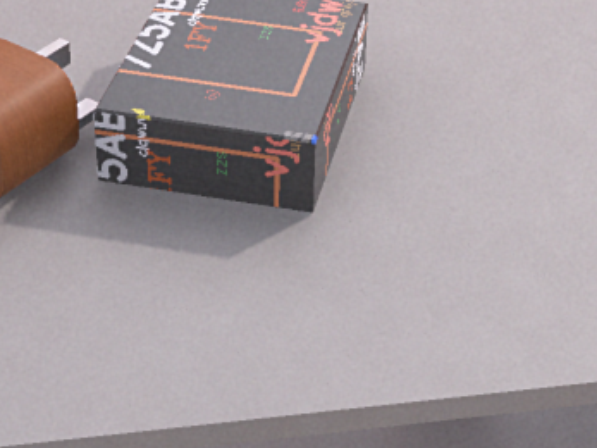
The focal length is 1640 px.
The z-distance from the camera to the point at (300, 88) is 0.516 metres.
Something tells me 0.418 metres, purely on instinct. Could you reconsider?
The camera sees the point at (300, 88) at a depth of 0.516 metres.
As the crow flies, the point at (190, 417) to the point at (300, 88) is 0.124 metres.
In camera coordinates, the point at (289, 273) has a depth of 0.487 metres.
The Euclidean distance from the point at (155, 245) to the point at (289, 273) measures 0.042 metres.
